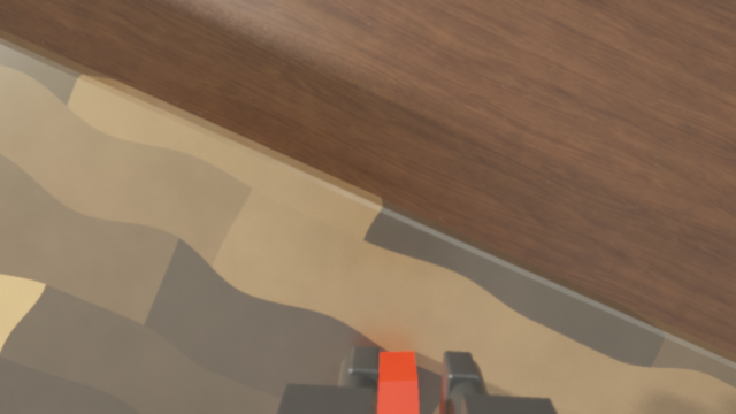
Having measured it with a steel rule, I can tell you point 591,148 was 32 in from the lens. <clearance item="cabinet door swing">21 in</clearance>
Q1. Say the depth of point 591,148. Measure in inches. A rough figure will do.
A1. It's 32 in away.

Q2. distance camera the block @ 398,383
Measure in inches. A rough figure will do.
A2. It's 6 in away.

